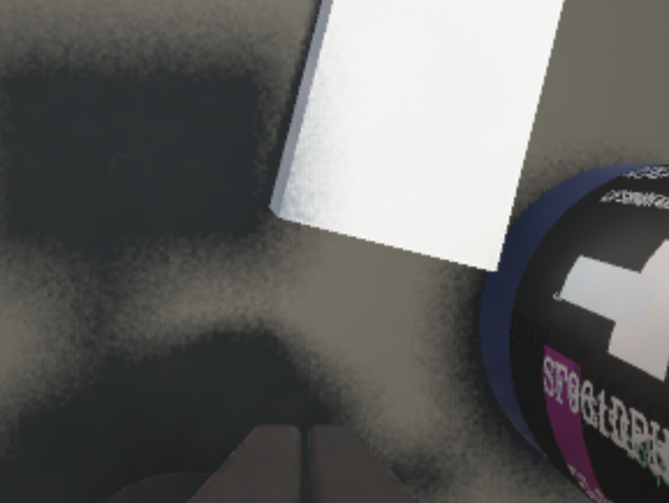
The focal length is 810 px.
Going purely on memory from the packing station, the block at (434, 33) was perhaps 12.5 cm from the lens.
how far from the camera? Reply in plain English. I'd estimate 12.3 cm.
